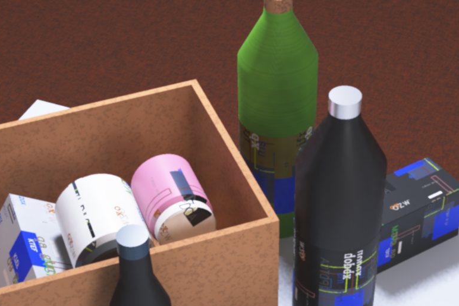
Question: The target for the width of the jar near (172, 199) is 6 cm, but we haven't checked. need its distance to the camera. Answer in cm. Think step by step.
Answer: Actual size ≈ 6.7 cm
Edges: (142, 213), (200, 186)
Size in the image = sqrt((200 - 142)^2 + (213 - 186)^2) = 64 px
Focal length ≈ 1080 px
Distance from the camera = focal length * actual size / size in the image = 1080 * 6.7 / 64 = 113.1 cm
